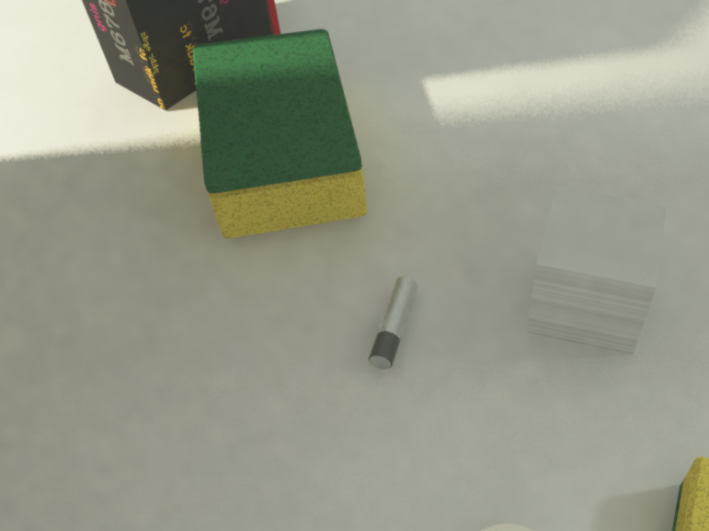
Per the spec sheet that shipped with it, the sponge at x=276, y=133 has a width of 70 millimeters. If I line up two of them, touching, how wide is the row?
140 millimeters
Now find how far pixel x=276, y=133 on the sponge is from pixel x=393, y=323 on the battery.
111 millimeters
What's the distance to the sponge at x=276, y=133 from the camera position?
363 millimeters
